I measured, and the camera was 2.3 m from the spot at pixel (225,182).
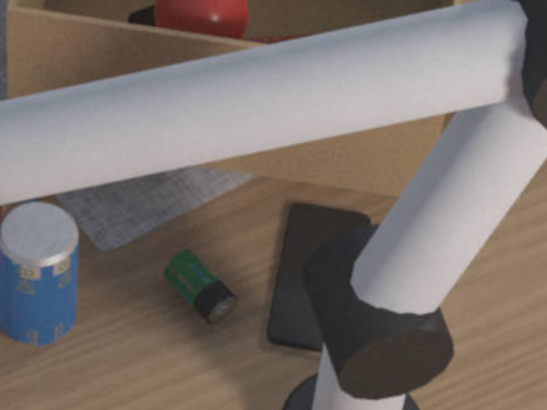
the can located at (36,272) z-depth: 2.07 m
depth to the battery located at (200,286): 2.18 m
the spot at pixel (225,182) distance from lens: 2.3 m
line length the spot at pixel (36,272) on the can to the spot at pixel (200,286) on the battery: 0.18 m
